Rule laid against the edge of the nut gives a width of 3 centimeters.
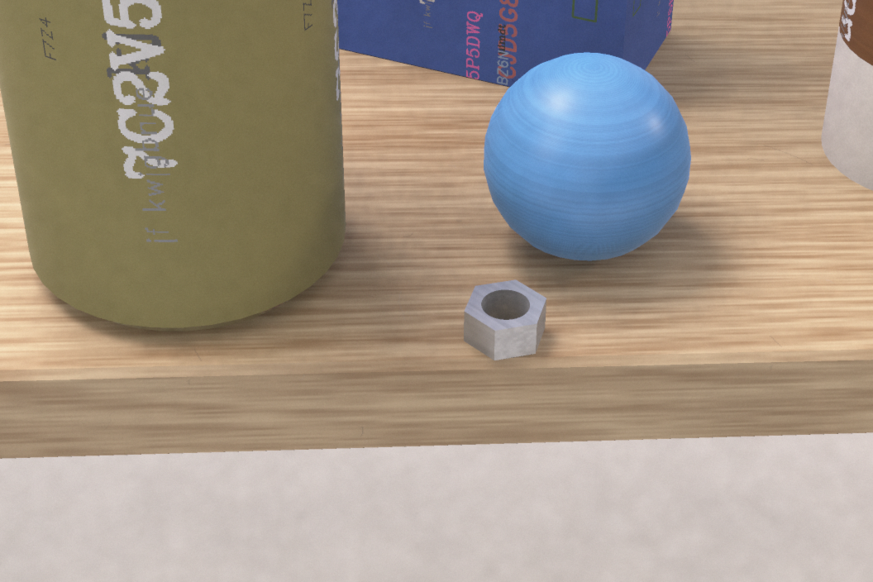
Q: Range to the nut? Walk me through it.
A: Actual span ≈ 3.0 cm, as given
Endpoints: (464, 319), (545, 319)
Span in pixels = 545 − 464 = 81 px
Focal length ≈ 1680 px
Distance = focal length × actual span ÷ span in pixels = 1680 × 3.0 ÷ 81 = 62.2 cm
